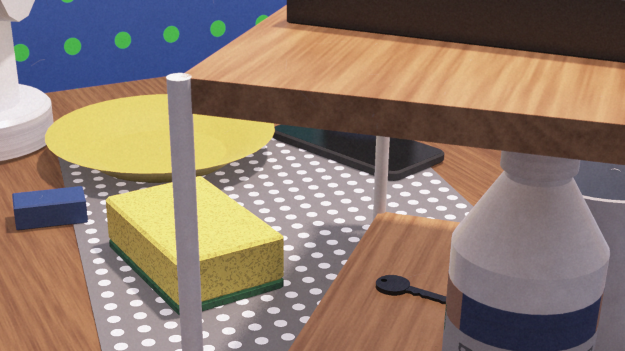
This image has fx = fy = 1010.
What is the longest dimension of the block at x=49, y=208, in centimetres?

4.9

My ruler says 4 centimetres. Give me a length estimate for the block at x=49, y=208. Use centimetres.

4

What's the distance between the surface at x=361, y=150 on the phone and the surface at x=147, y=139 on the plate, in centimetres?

14.7

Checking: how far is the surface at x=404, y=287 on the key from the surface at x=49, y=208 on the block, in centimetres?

21.1

